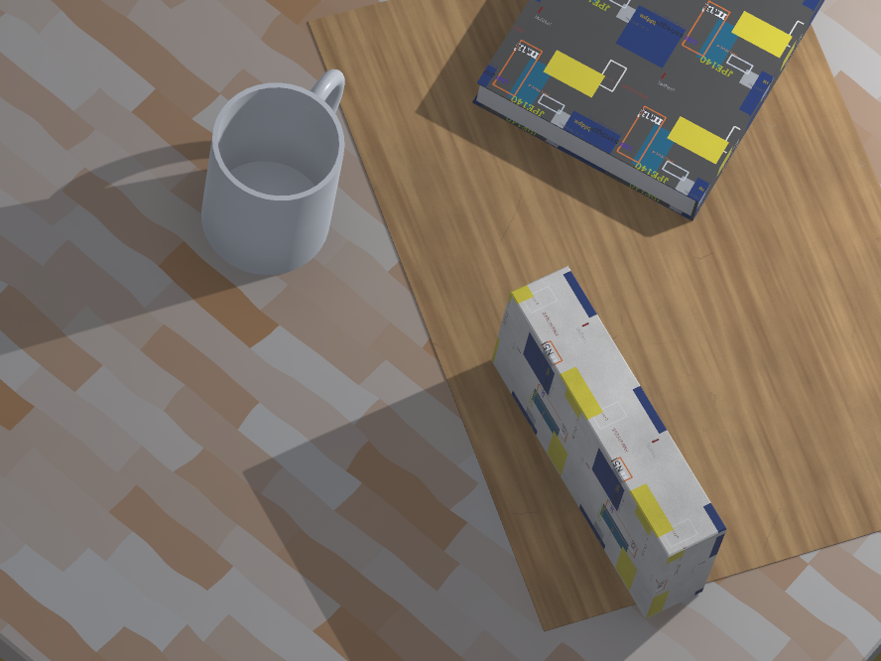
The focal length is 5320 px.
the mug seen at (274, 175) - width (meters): 0.07
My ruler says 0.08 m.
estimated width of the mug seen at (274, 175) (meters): 0.08
